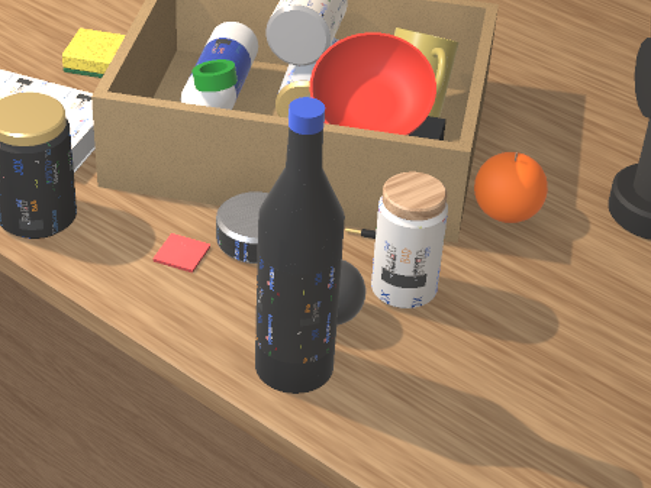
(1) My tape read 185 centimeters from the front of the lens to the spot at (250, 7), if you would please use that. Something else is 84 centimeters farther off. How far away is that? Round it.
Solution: That comes to 269 centimeters.
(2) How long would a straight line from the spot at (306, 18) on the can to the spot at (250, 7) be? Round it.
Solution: I get 18 centimeters.
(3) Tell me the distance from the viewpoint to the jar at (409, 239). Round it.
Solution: The camera is 148 centimeters from the jar at (409, 239).
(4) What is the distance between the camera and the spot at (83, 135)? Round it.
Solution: Depth: 170 centimeters.
